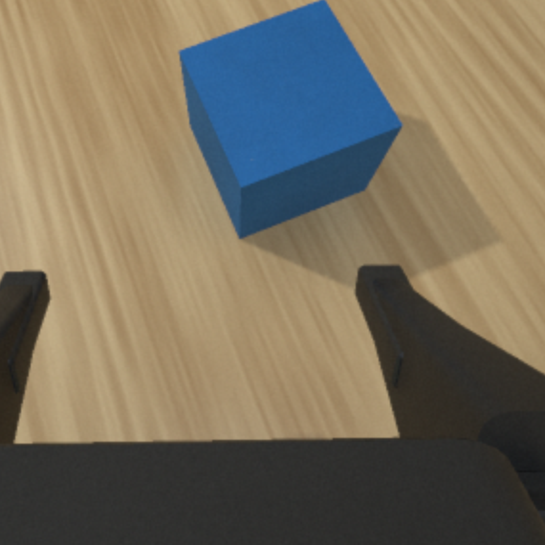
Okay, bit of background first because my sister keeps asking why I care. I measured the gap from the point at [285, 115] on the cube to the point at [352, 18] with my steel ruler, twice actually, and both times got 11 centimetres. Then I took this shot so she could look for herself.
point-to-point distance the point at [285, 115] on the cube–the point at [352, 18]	11 centimetres.
